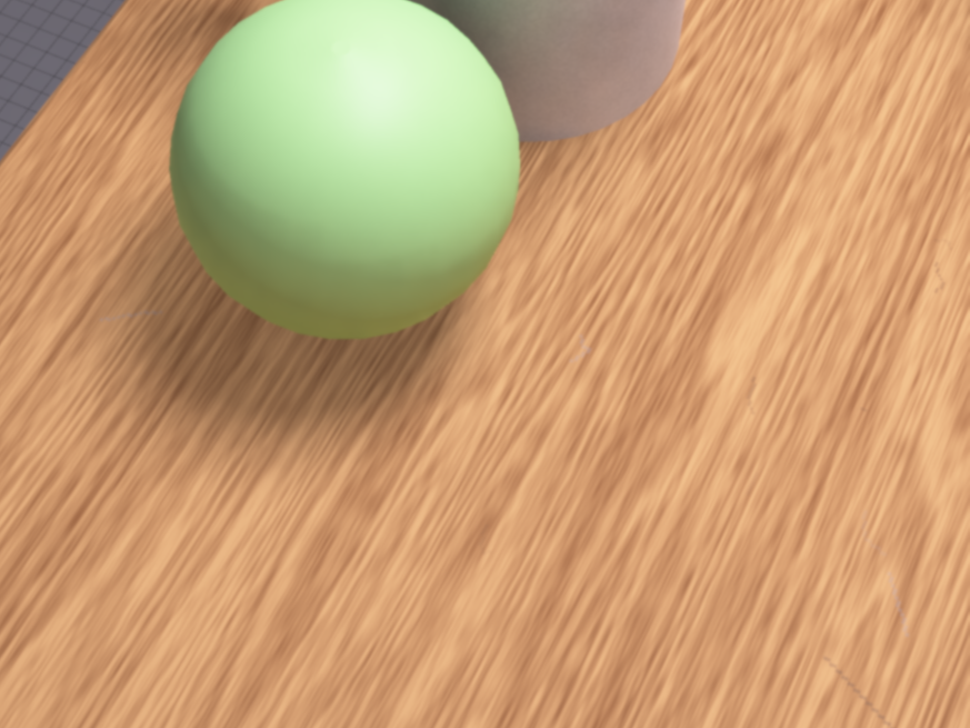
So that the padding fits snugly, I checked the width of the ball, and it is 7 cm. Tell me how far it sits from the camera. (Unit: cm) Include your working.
Real size = 7.0 cm (from the question)
Edge pixels: (200, 261), (488, 63)
Size in pixels = √((488 - 200)² + (261 - 63)²) = 349 px
Focal length ≈ 2180 px
Distance from the camera = focal length · real size / size in pixels = 2180 · 7.0 / 349 = 43.7 cm
